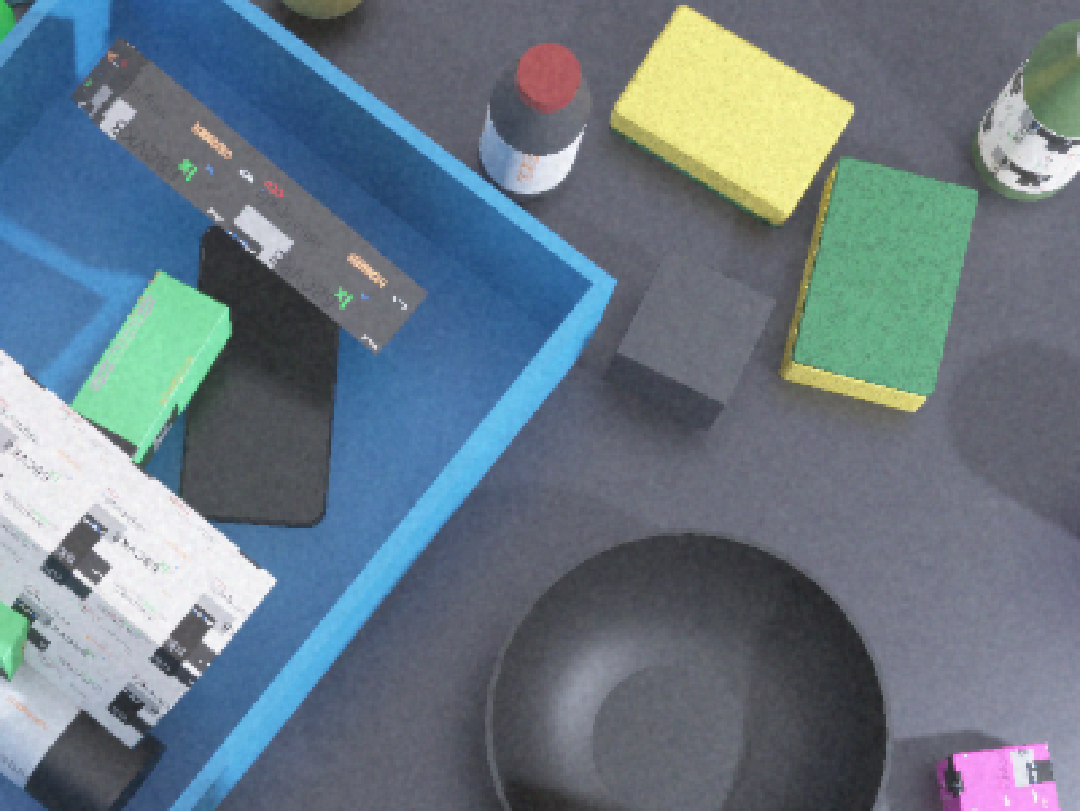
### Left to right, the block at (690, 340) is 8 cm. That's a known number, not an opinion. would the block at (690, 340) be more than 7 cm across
Yep.

